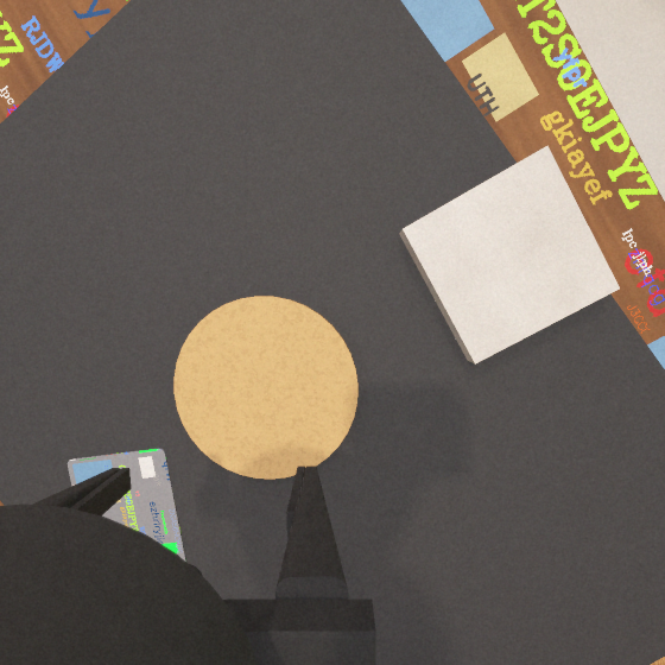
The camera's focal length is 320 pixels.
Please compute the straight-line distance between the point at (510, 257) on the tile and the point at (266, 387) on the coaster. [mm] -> 126
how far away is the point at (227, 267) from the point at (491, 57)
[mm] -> 153
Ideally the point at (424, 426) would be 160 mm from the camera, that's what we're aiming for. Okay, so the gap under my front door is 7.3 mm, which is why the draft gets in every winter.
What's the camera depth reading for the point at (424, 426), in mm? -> 156
